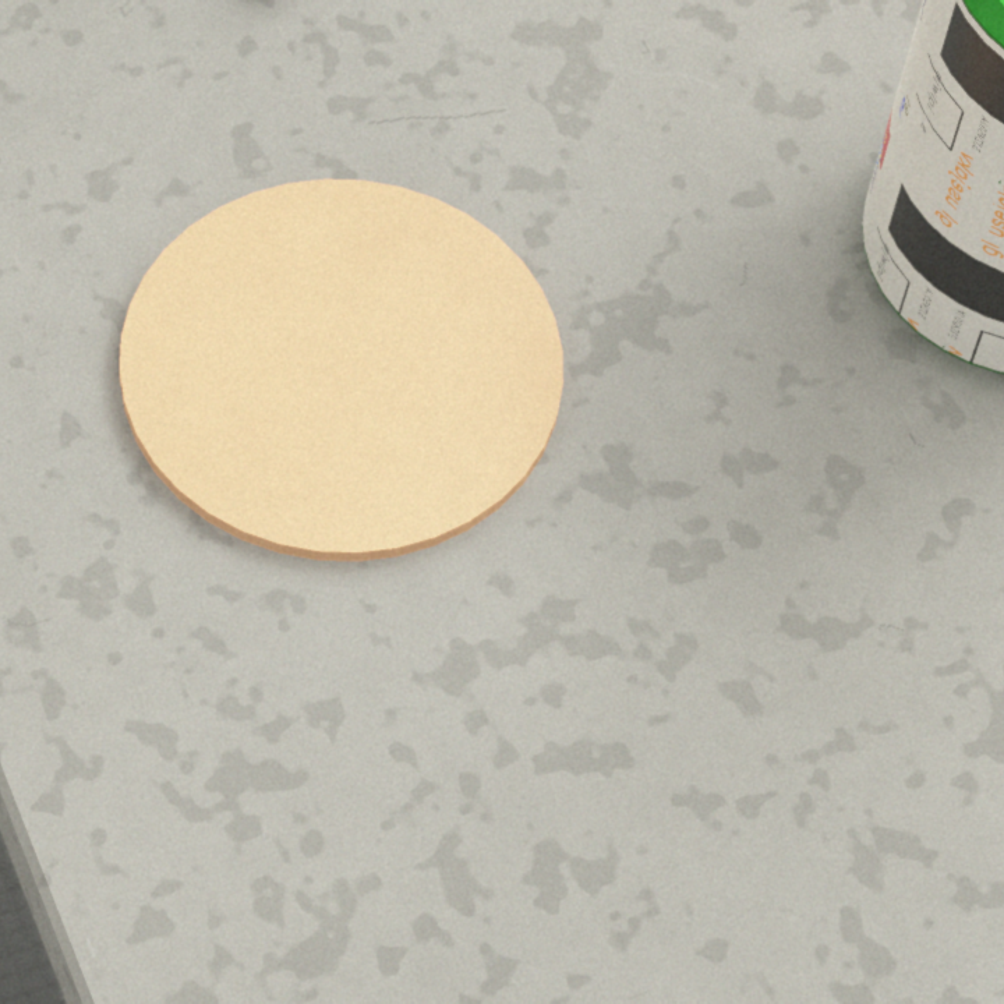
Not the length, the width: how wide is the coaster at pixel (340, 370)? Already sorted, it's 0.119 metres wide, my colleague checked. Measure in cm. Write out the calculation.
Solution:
Physical size = 11.9 cm (given)
So the width is 11.9 cm.
